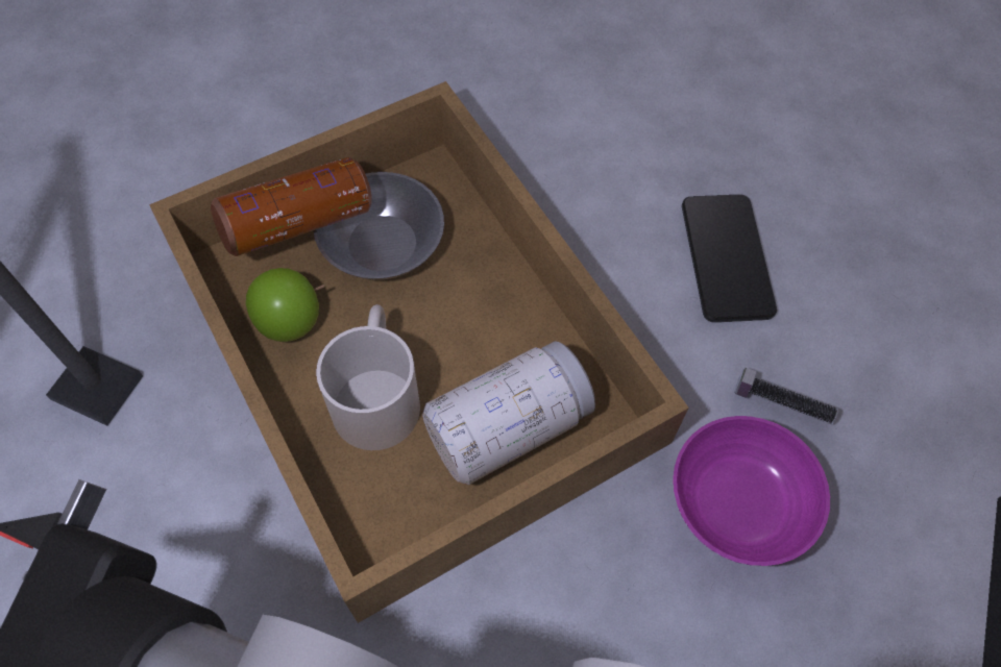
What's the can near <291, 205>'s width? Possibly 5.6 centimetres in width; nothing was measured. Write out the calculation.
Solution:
Depth ≈ 79.2 cm
Endpoints: (283, 177), (301, 234)
Size in pixels = sqrt((301 - 283)^2 + (234 - 177)^2) = 60 px
Focal length ≈ 900 px
Real size = depth * size in pixels / focal length = 79.2 * 60 / 900 = 5.3 cm
